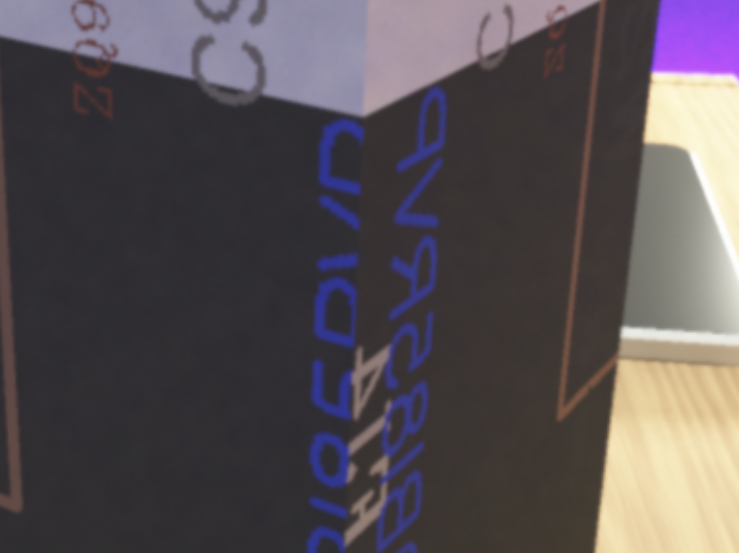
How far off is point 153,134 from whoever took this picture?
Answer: 16.1 centimeters
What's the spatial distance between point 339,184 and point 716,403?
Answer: 20.2 centimeters
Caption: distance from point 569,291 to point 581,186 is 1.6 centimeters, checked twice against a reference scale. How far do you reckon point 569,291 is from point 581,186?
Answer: 1.6 centimeters
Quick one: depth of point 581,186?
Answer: 20.7 centimeters
